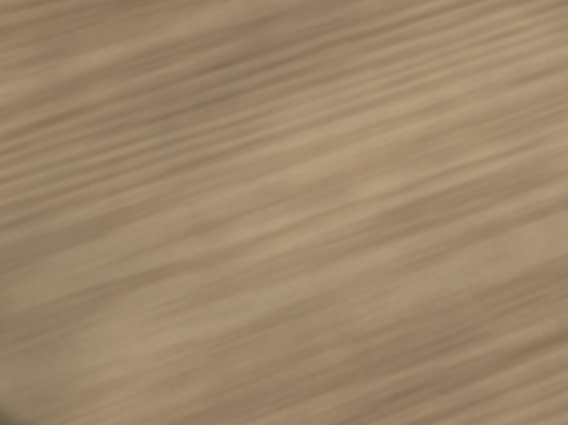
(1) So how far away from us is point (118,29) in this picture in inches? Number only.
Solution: 11.6
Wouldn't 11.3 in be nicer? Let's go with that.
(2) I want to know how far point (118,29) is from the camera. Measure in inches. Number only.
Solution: 11.6
